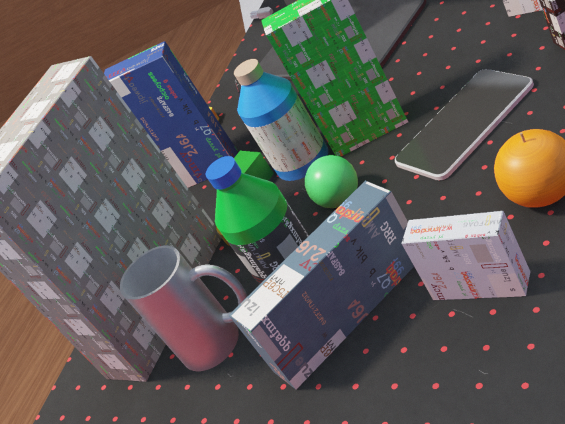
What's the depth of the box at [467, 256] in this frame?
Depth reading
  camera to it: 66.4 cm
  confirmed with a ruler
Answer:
66.4 cm
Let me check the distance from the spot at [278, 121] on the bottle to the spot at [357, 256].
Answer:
22.2 cm
